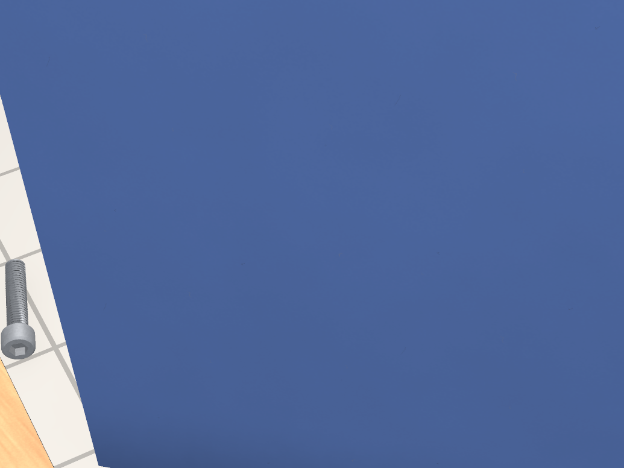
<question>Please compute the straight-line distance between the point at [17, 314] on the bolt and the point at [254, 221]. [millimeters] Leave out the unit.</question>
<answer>174</answer>
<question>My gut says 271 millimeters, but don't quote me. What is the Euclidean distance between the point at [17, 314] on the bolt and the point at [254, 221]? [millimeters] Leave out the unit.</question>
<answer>174</answer>
